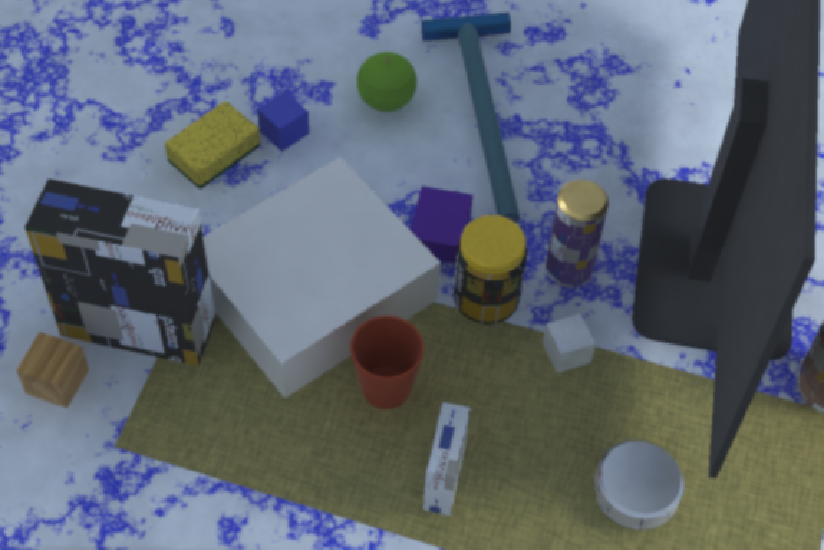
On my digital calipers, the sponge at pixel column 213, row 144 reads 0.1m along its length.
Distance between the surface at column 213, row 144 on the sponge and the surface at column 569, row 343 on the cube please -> 0.5m
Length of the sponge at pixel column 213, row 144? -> 0.1m
